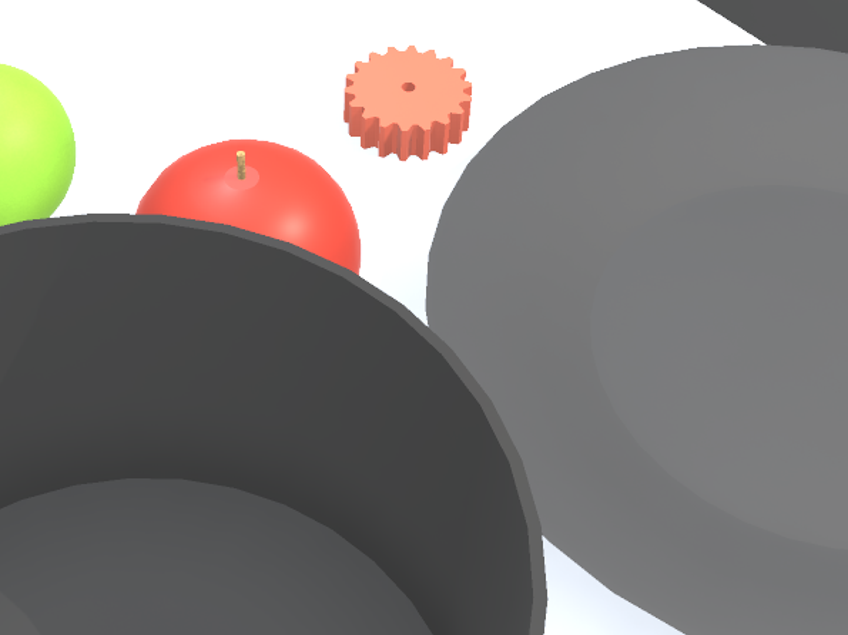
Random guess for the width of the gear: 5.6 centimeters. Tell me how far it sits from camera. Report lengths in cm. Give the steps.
True span ≈ 4.7 cm
Edge pixels: (344, 103), (471, 103)
Apparent span = 471 - 344 = 127 px
Focal length ≈ 1560 px
Depth = focal length · true span / apparent span = 1560 · 4.7 / 127 = 57.7 cm
